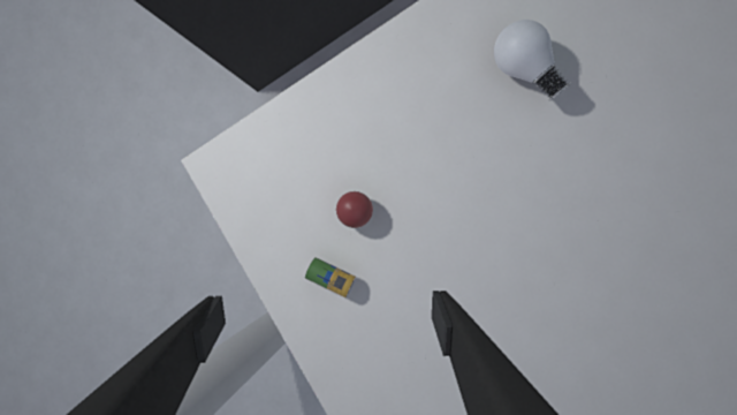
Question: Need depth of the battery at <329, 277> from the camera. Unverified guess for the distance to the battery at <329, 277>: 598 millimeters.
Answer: Its depth is about 428 millimeters.

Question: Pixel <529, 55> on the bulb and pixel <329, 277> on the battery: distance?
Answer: About 295 millimeters apart.

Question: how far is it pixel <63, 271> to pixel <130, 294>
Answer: That's roughly 238 millimeters.

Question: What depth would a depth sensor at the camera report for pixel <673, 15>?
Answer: 413 millimeters from the camera.

